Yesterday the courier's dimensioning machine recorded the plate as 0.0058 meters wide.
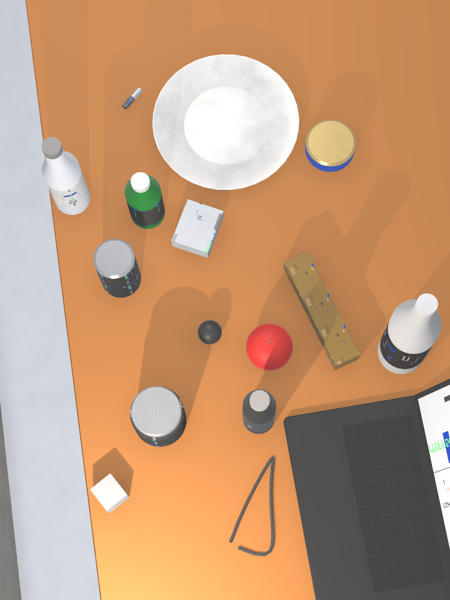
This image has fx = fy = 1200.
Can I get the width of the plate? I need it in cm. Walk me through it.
0.0058 meters can't be right, so I'll go by the picture.
Depth ~ 205.8 cm
Opposite edges: (152, 122), (298, 122)
Apparent size = 298 - 152 = 146 px
Real size = depth * apparent size / focal length = 205.8 * 146 / 1200 = 25.0 cm
